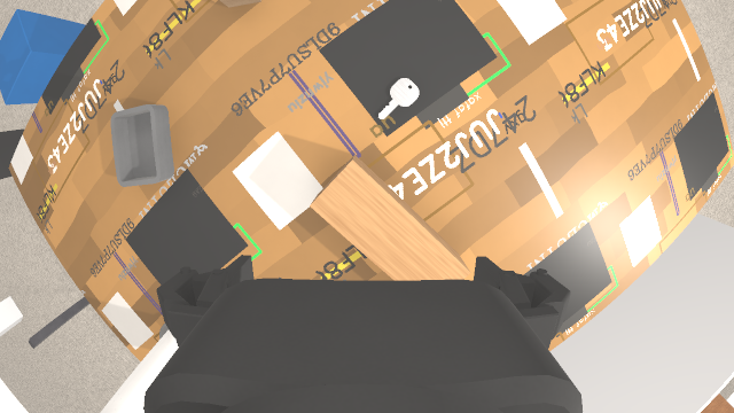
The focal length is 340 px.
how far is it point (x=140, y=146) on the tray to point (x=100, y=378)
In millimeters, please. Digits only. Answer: 2191
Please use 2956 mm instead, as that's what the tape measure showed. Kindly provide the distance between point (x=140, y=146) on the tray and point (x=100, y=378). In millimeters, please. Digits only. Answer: 2956
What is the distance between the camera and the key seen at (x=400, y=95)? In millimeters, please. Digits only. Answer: 460
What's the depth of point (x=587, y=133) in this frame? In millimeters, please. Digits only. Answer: 473
